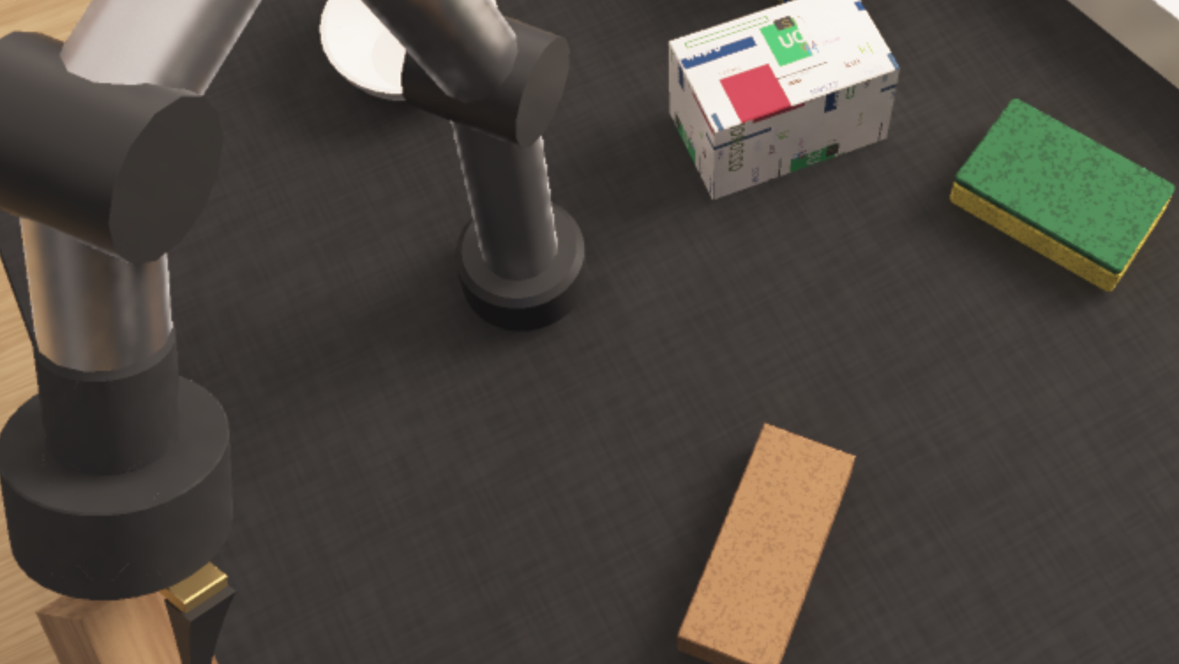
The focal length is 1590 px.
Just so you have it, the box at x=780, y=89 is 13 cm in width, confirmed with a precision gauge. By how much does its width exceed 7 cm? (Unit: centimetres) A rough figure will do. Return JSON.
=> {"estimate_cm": 6}
